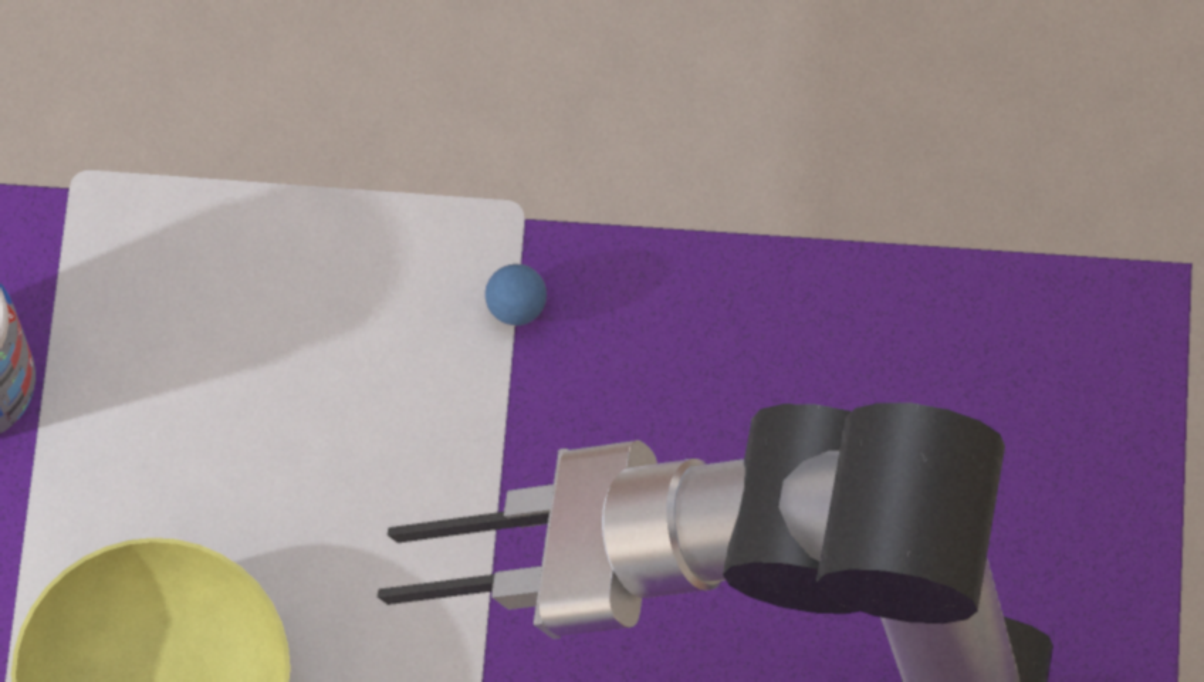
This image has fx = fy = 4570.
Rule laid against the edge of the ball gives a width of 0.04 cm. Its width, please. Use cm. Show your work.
0.04 cm can't be right, so I'll go by the picture.
Distance from the camera ~ 293.4 cm
Opposite edges: (486, 294), (545, 294)
Span in pixels = 545 - 486 = 59 px
True span = distance from the camera * span in pixels / focal length = 293.4 * 59 / 4570 = 3.8 cm
